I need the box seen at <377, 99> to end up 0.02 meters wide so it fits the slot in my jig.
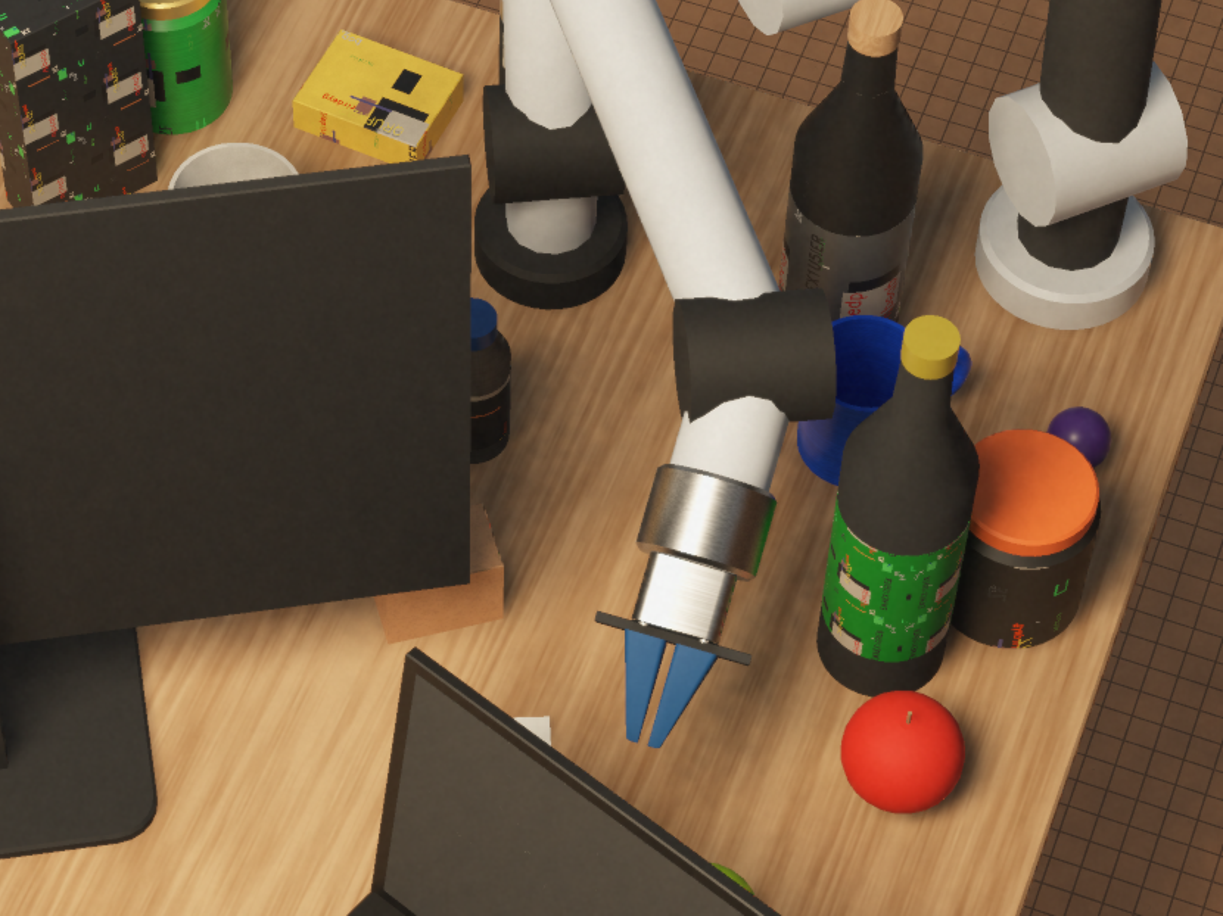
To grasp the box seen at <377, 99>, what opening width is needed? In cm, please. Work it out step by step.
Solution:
Distance ≈ 246.0 cm
Endpoints: (310, 75), (445, 126)
Span in the image = √((445 − 310)² + (126 − 75)²) = 144 px
Focal length ≈ 3790 px
True span = distance × span in the image ÷ focal length = 246.0 × 144 ÷ 3790 = 9.3 cm
